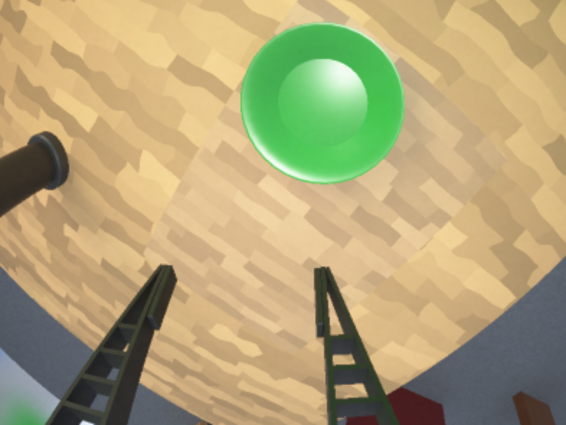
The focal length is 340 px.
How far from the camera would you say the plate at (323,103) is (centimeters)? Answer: 31.8
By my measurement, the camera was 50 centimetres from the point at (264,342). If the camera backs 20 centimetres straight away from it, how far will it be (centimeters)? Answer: 70
